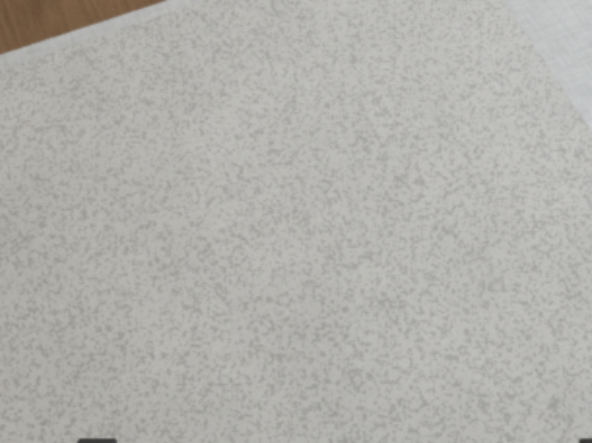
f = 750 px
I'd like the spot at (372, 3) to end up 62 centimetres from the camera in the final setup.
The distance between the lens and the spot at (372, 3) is 44.3 centimetres.
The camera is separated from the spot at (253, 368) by 35.5 centimetres.
